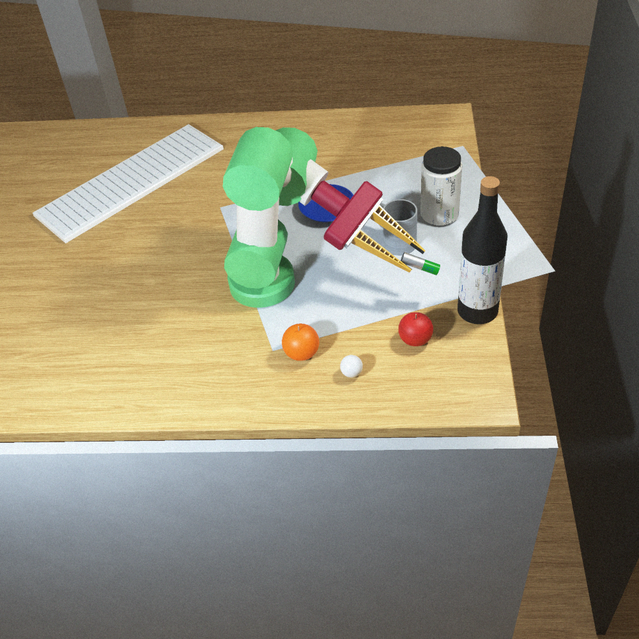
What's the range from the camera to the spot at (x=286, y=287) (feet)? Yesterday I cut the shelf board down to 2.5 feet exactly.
5.4 feet
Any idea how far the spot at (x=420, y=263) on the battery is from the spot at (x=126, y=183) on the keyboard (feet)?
2.4 feet
